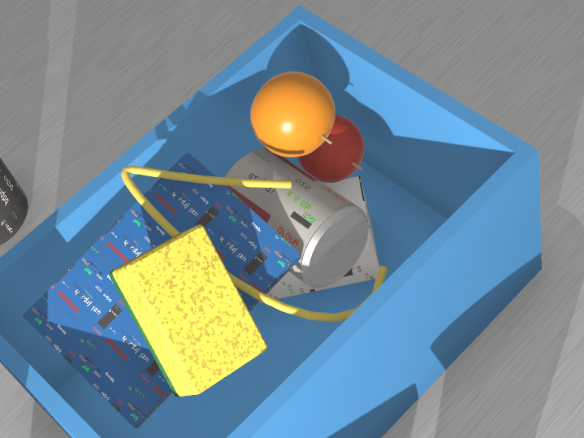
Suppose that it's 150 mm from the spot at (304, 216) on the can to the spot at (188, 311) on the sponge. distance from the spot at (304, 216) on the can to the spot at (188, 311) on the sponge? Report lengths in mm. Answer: Taking depth into account, the spot at (304, 216) on the can and the spot at (188, 311) on the sponge are 150 mm apart.
